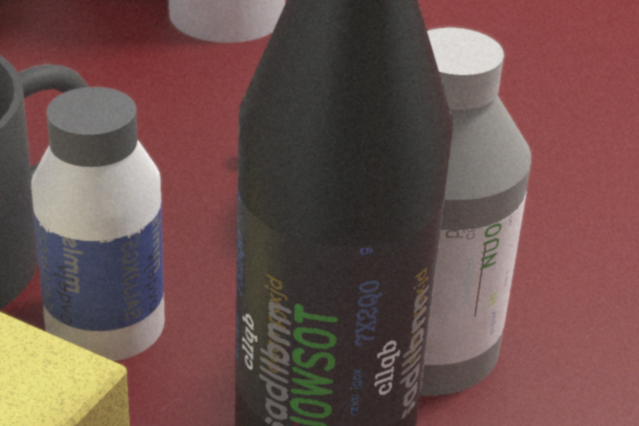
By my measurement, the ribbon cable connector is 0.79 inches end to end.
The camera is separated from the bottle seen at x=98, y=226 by 18 inches.
